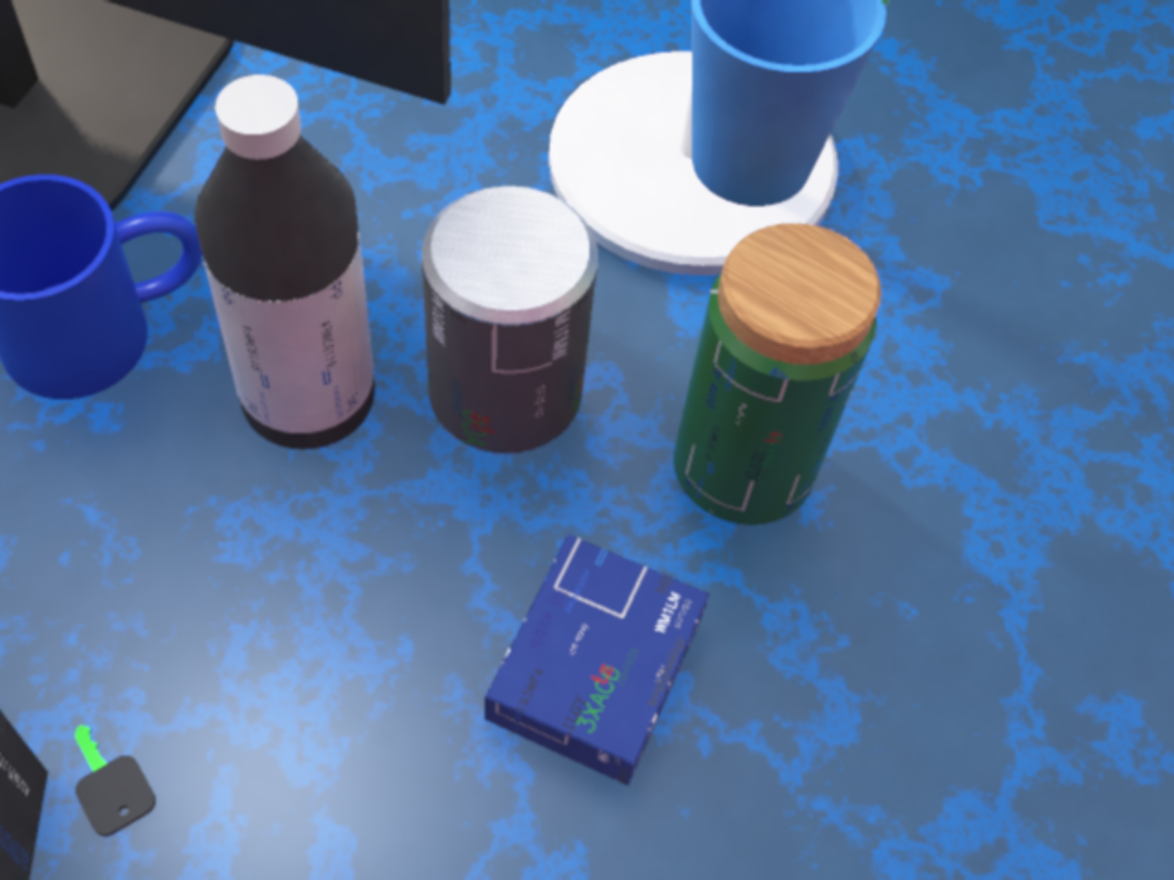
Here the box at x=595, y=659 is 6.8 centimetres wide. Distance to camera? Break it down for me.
True size ≈ 6.8 cm (given)
Endpoints: (521, 624), (670, 690)
Size in pixels = √((670 − 521)² + (690 − 624)²) = 163 px
Focal length ≈ 1420 px
Distance = focal length × true size ÷ size in pixels = 1420 × 6.8 ÷ 163 = 59.2 cm
